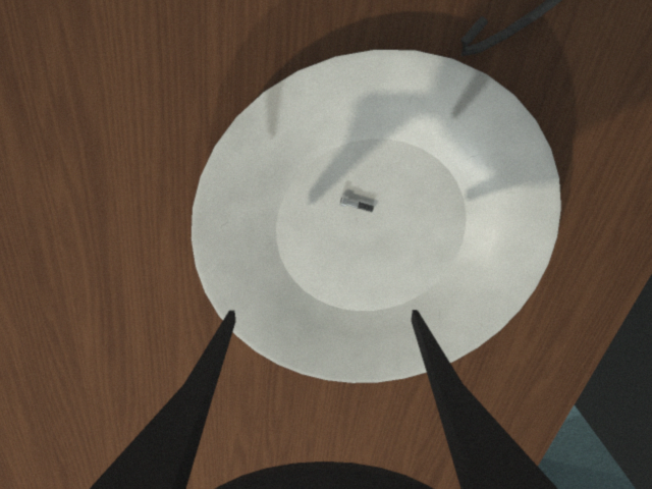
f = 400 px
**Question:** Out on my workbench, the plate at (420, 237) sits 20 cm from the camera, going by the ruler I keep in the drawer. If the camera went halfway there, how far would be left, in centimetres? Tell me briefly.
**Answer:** That comes to 10 cm.

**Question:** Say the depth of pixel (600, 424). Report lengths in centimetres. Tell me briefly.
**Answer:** That's 60 cm.

